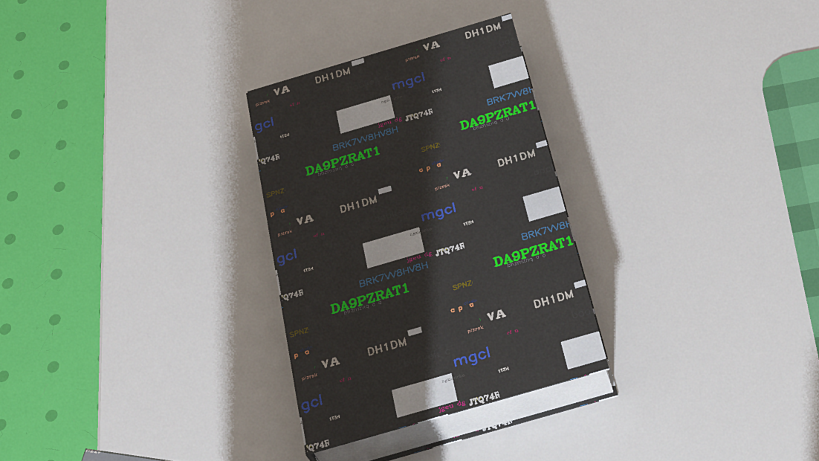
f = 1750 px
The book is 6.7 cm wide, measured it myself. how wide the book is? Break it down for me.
Actual span = 6.7 cm (given)
So the width is 6.7 cm.
